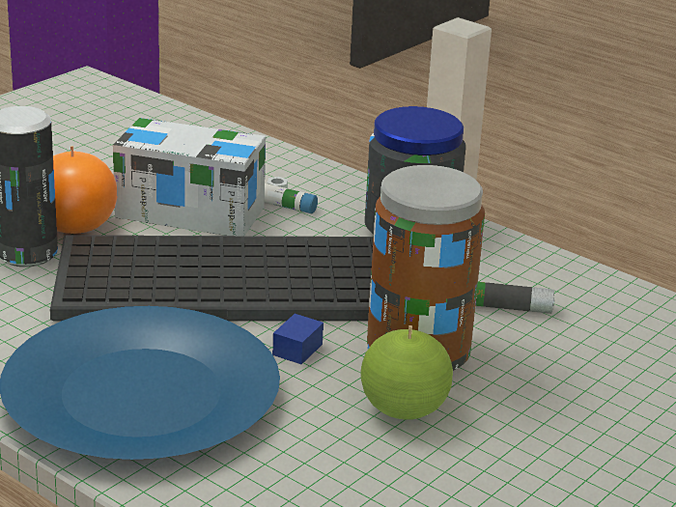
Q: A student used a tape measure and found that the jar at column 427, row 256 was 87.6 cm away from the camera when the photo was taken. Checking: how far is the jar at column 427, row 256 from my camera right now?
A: 87.6 cm
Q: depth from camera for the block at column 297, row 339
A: ~92.4 cm
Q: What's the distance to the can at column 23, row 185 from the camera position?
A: ~99.1 cm
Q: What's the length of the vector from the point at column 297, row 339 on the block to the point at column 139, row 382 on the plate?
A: ~10.3 cm
